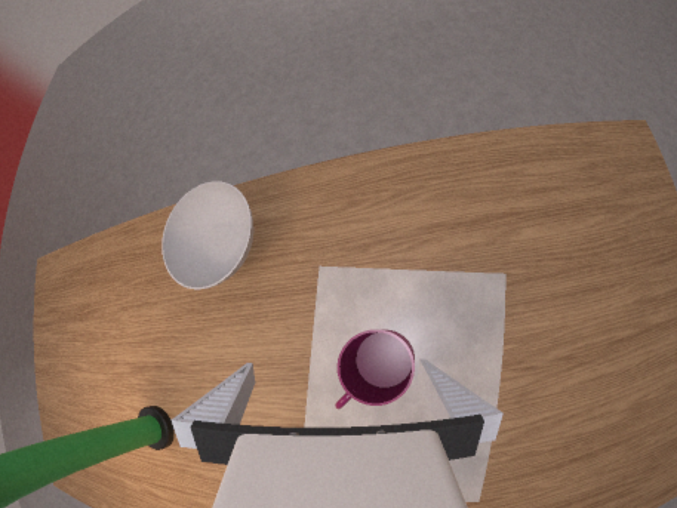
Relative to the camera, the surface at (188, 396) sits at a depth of 51.4 centimeters.
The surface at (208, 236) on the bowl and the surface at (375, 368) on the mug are 37.5 centimeters apart.
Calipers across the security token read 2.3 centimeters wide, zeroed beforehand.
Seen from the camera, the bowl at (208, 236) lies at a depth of 57.2 centimeters.
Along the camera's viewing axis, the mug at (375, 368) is 45.2 centimeters out.
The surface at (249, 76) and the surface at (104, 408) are 202.8 centimeters apart.
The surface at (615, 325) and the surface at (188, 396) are 73.7 centimeters apart.
